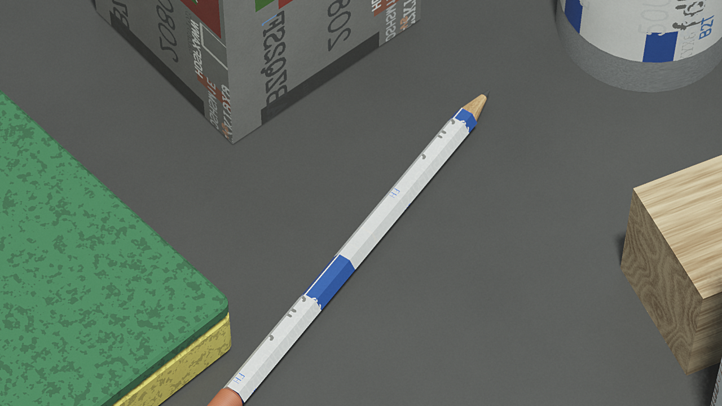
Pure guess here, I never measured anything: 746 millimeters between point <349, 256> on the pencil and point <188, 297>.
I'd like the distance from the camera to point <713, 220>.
678 millimeters
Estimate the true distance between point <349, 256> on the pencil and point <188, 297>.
55 millimeters
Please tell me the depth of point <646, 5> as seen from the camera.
721 millimeters
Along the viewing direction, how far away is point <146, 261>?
688 millimeters
